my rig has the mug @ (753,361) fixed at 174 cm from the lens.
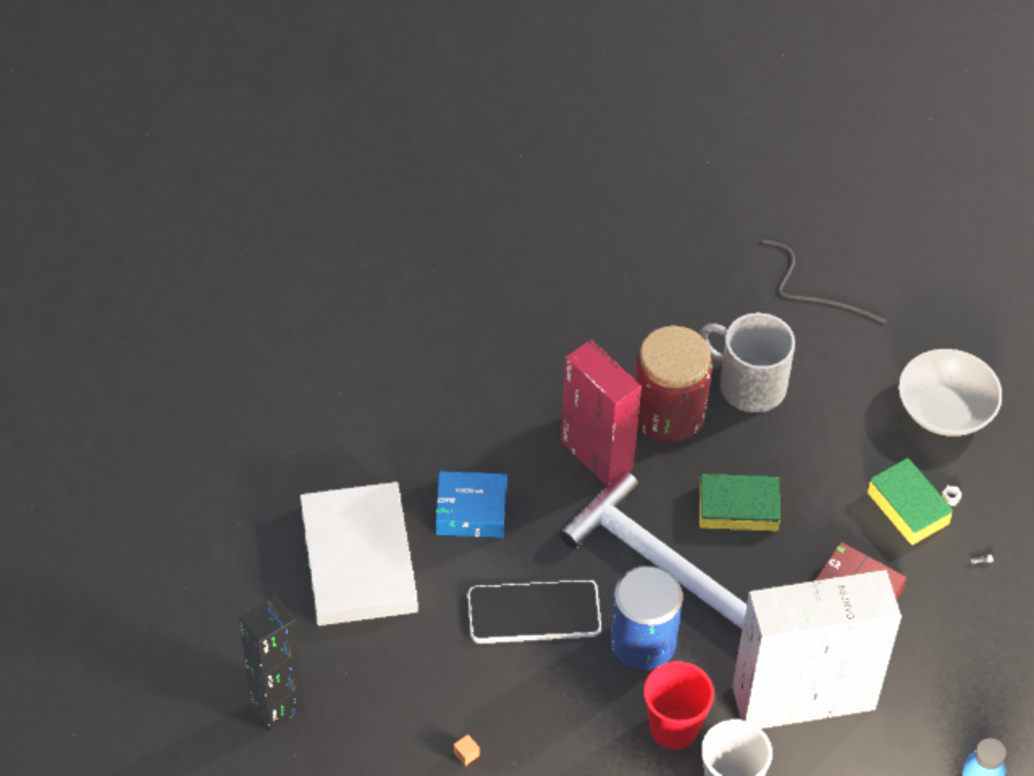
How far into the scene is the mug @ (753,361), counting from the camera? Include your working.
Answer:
Distance from the camera ~ 174.0 cm, as given
There's nothing to calculate: the depth is 174.0 cm.
